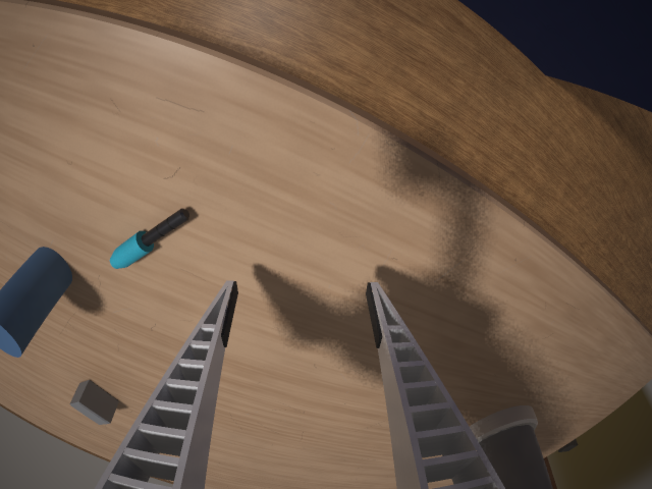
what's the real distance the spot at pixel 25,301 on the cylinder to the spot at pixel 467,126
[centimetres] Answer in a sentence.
A straight line from the spot at pixel 25,301 on the cylinder to the spot at pixel 467,126 would be 106.2 centimetres long.
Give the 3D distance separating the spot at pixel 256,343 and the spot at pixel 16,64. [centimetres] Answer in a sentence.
Measured in 3D, the distance from the spot at pixel 256,343 to the spot at pixel 16,64 is 21.1 centimetres.
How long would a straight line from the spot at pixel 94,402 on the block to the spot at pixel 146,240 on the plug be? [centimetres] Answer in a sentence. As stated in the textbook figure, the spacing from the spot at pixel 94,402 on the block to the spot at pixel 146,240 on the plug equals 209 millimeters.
As the crow flies, the spot at pixel 94,402 on the block to the spot at pixel 146,240 on the plug is 20.9 centimetres.
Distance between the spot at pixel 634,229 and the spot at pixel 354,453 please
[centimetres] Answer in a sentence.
Measured point to point, the spot at pixel 634,229 and the spot at pixel 354,453 are 174.3 centimetres apart.
